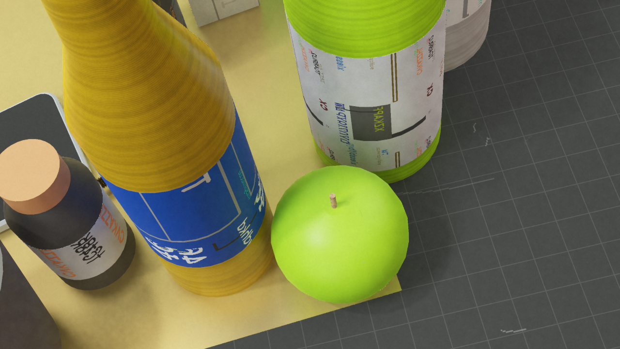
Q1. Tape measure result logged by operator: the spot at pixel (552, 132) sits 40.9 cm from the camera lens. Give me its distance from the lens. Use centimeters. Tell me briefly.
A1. 40.9 cm, as you mentioned.

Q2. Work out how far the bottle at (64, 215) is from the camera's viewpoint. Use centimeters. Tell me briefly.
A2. Depth: 34.3 cm.

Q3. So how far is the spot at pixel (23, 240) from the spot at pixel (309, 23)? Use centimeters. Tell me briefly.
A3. Straight line: 15.1 cm.

